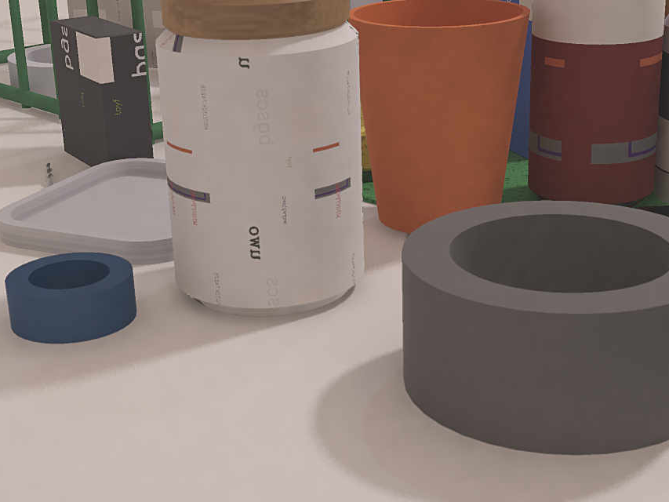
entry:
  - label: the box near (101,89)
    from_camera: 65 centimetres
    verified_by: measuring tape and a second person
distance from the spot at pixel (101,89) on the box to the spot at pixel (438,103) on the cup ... 21.2 centimetres
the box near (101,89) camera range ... 65 centimetres
